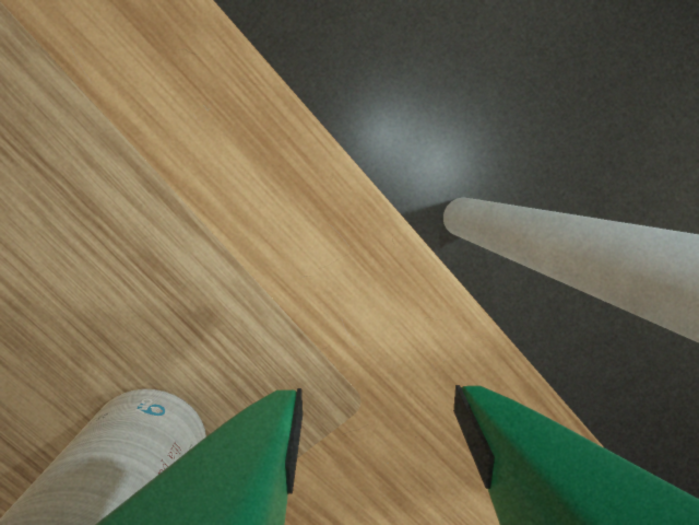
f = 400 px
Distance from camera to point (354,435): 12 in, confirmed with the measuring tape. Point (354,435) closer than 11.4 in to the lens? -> No
